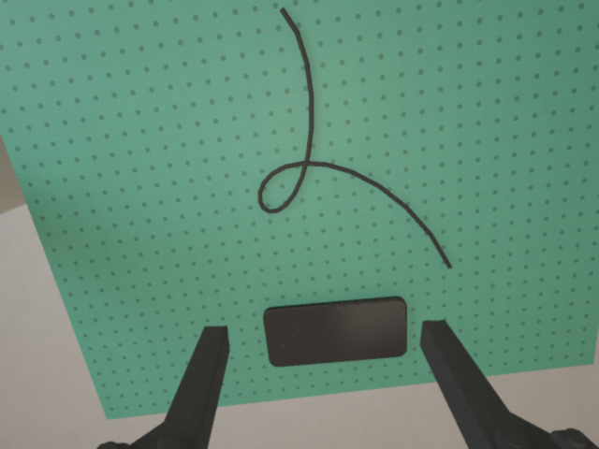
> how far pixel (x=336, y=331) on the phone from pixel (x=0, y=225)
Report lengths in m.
1.31 m
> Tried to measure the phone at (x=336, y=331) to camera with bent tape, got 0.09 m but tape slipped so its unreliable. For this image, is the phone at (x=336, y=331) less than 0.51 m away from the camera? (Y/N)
Y
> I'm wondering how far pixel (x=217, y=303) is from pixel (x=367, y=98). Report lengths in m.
0.24 m
